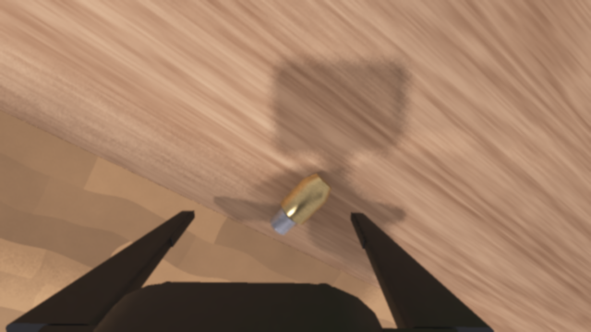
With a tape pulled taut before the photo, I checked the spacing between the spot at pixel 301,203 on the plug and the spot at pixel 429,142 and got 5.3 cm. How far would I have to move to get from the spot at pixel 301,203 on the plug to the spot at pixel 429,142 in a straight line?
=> 5.3 cm
